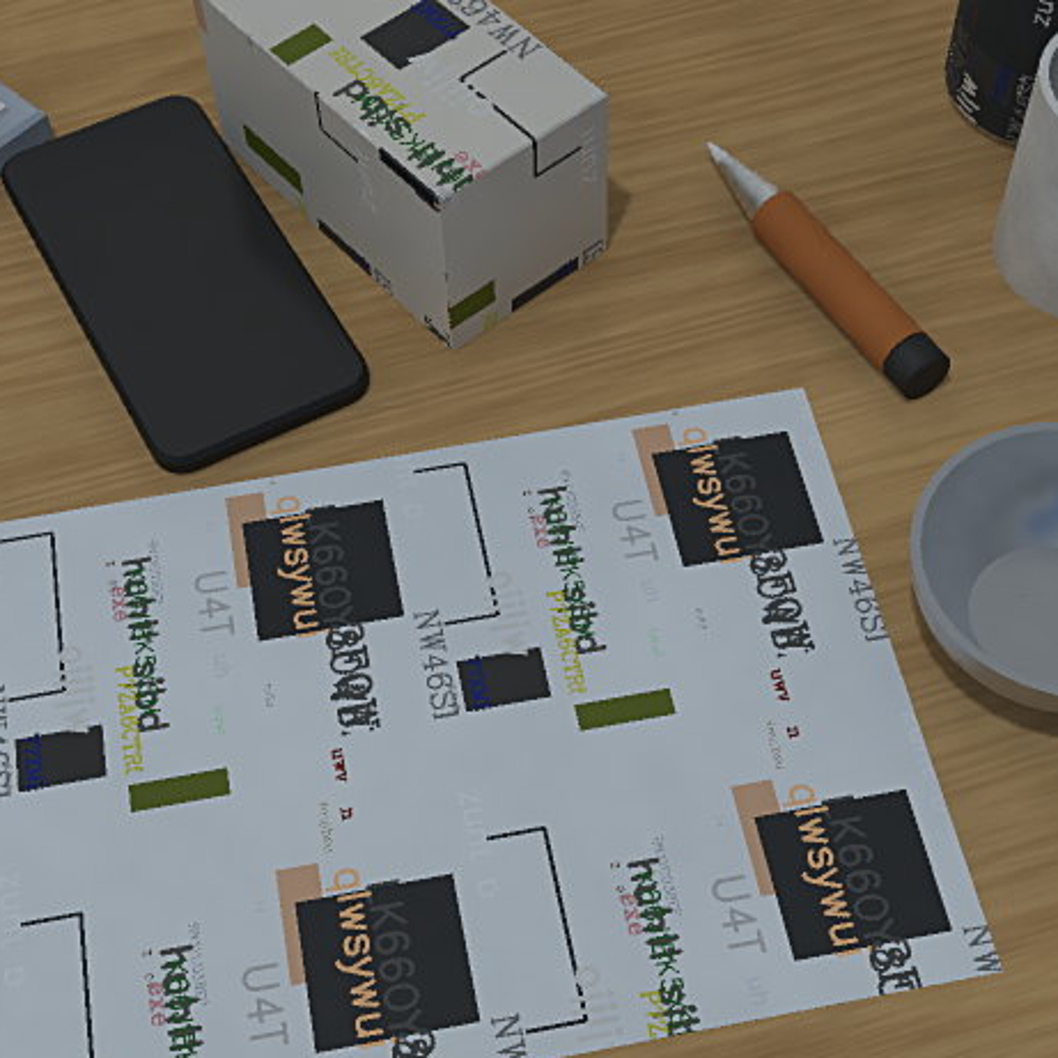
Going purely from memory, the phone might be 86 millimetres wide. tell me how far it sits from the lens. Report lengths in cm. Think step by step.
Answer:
True span ≈ 7.6 cm
Endpoints: (86, 332), (277, 227)
Apparent span = √((277 − 86)² + (332 − 227)²) = 218 px
Focal length ≈ 1850 px
Distance from the camera = focal length × true span / apparent span = 1850 × 7.6 / 218 = 64.5 cm
